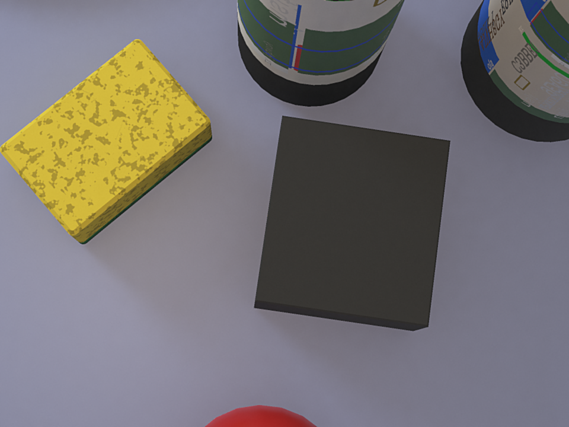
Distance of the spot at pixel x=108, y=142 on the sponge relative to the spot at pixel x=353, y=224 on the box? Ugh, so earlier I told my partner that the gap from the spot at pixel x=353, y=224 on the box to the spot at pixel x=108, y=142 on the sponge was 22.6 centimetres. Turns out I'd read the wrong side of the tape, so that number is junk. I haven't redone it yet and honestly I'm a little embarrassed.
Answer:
12.3 centimetres
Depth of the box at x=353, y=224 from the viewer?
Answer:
47.7 centimetres
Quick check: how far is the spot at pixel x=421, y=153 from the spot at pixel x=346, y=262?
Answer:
6.3 centimetres
